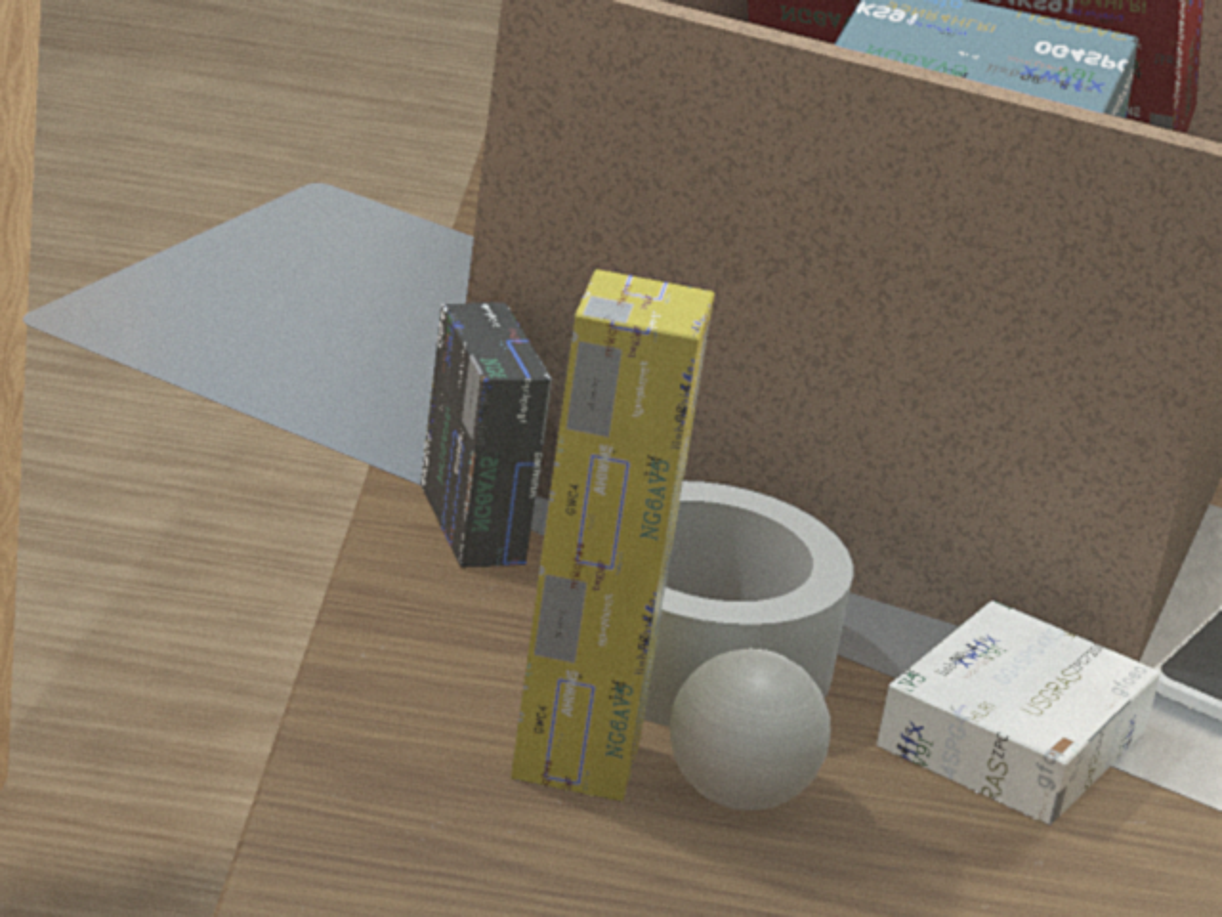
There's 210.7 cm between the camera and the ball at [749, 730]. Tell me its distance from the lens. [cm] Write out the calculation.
Distance = 210.7 cm (from the question)
No estimate is needed, so the answer is 210.7 cm.
